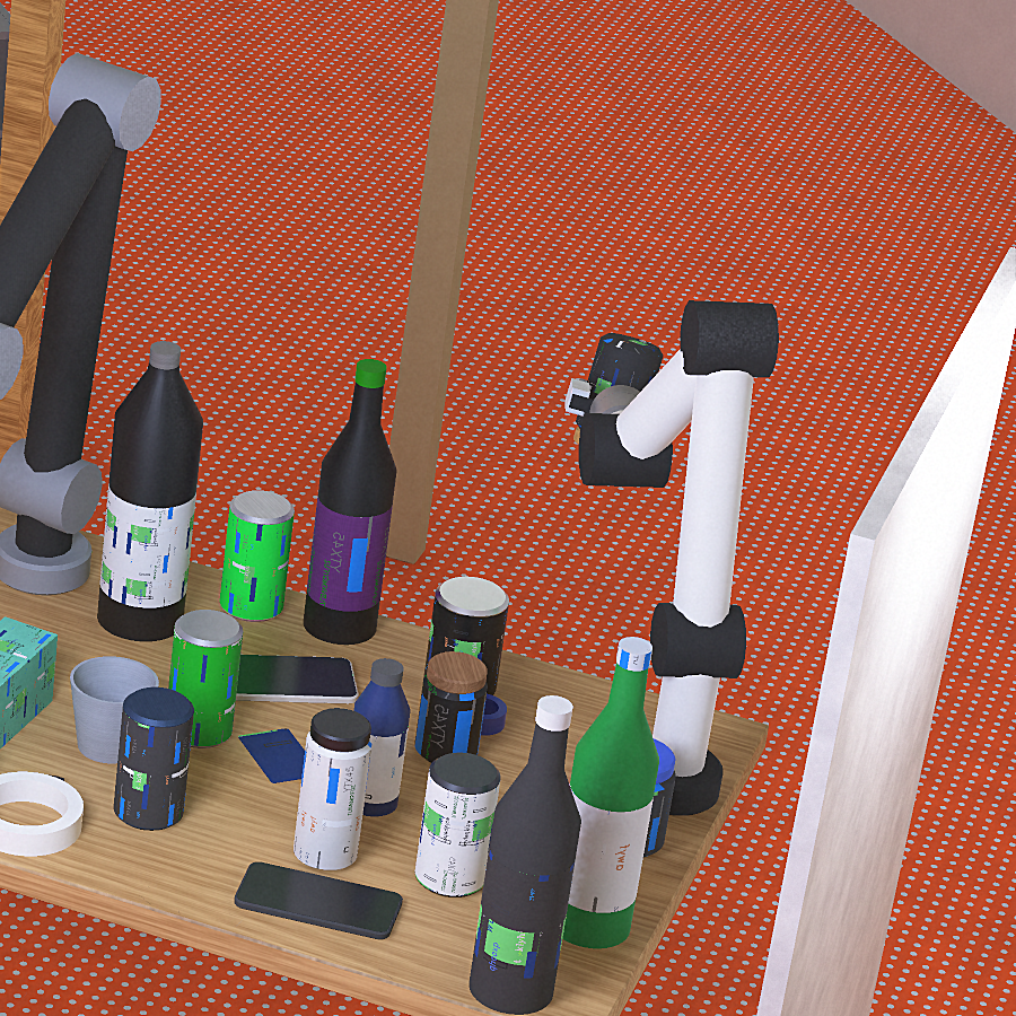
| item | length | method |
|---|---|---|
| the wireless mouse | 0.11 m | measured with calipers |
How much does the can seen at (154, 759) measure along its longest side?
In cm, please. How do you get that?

Depth ≈ 363.9 cm
Edge pixels: (147, 830), (160, 687)
Size in pixels = √((160 − 147)² + (830 − 687)²) = 144 px
Focal length ≈ 3910 px
Actual size = depth × size in pixels ÷ focal length = 363.9 × 144 ÷ 3910 = 13.4 cm
